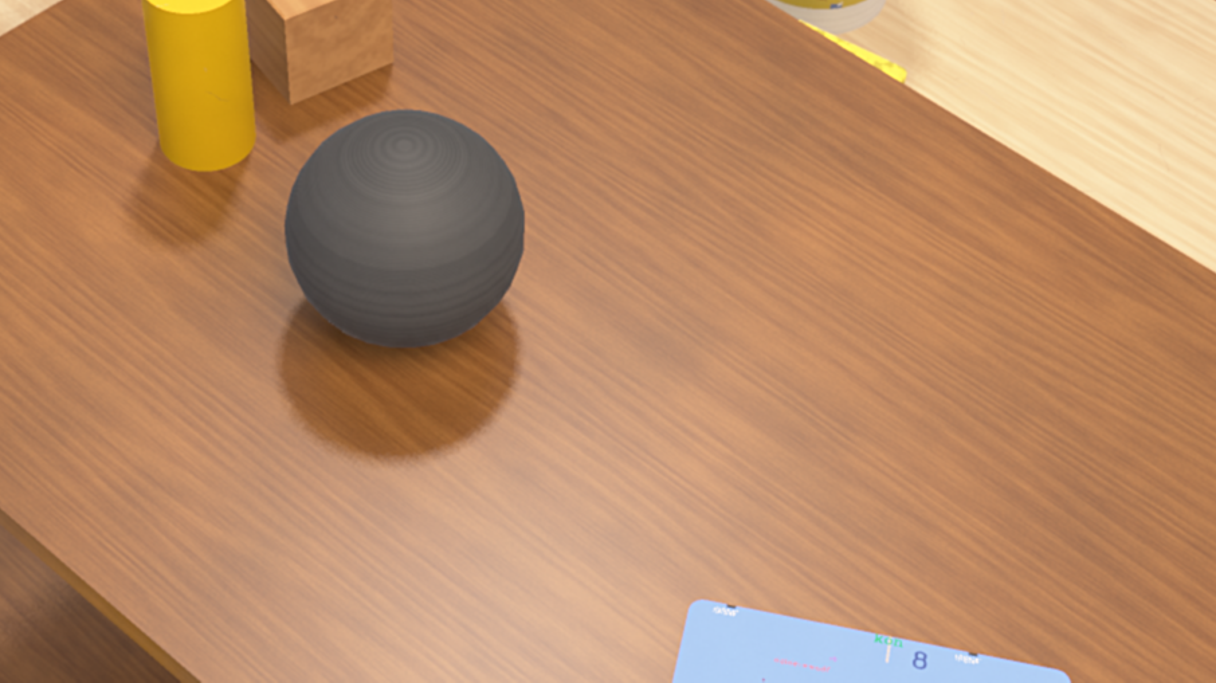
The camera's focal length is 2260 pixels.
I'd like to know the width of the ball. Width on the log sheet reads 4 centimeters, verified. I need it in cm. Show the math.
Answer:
Real size = 4.0 cm (your figure)
Answer: 4.0 cm
